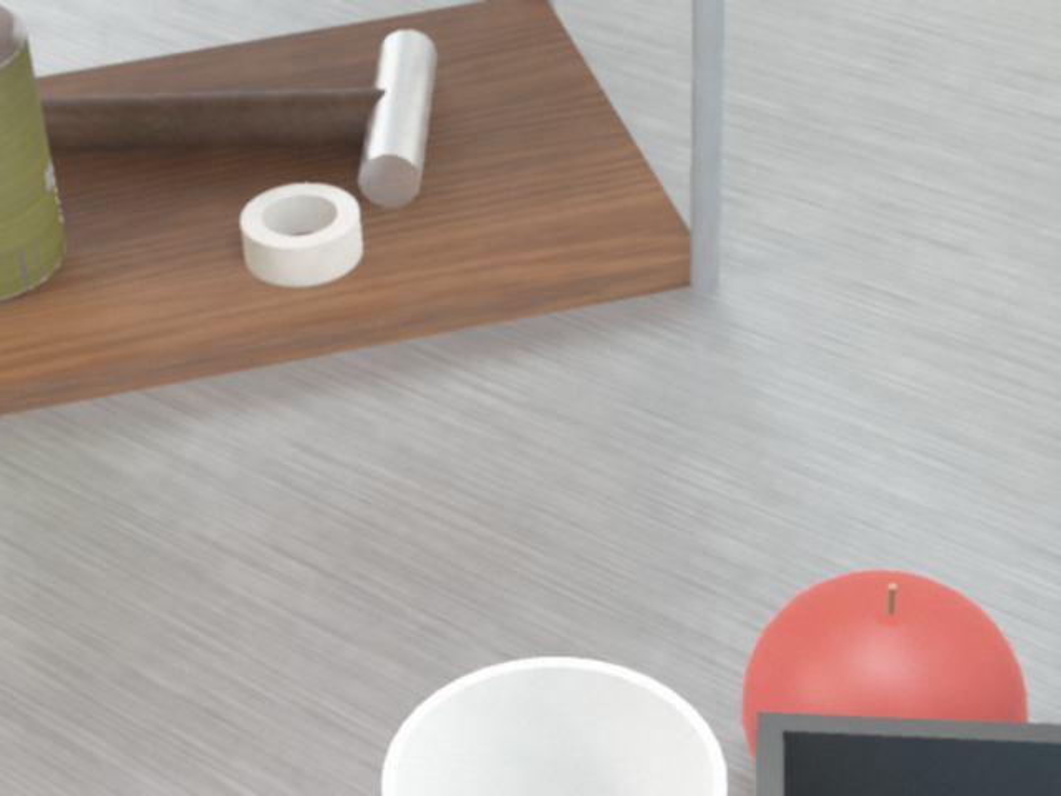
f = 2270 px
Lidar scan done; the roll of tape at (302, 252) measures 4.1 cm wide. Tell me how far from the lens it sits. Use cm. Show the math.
Physical size ≈ 4.1 cm (your figure)
Endpoints: (244, 240), (359, 229)
Size in the image = √((359 - 244)² + (240 - 229)²) = 116 px
Depth = focal length · physical size / size in the image = 2270 · 4.1 / 116 = 80.2 cm
